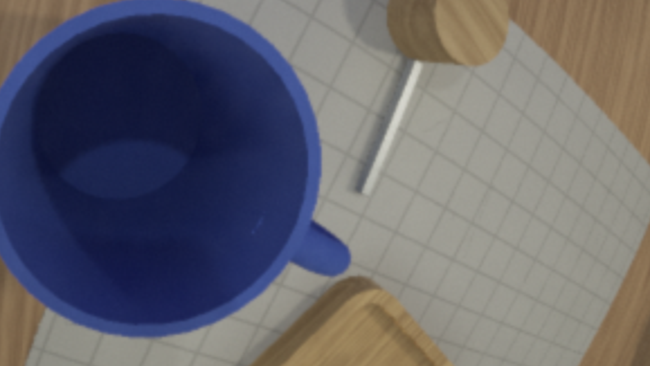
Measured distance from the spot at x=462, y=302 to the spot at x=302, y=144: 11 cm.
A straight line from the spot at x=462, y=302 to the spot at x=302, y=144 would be 11 cm long.
